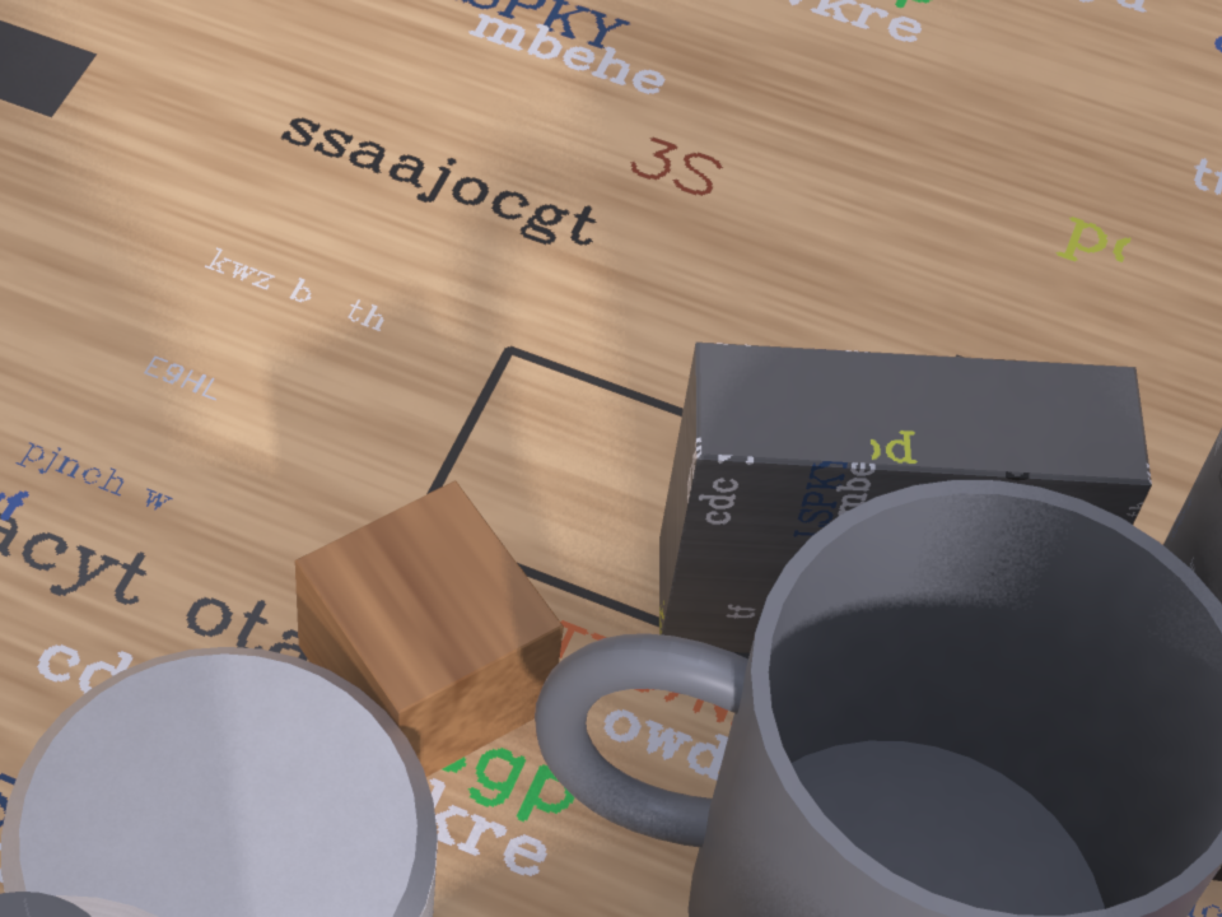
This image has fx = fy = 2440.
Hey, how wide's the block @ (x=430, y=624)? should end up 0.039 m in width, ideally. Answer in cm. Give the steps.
Depth ≈ 50.3 cm
Edges: (353, 685), (516, 564)
Size in pixels = √((516 - 353)² + (685 - 564)²) = 203 px
Actual size = depth × size in pixels / focal length = 50.3 × 203 / 2440 = 4.2 cm
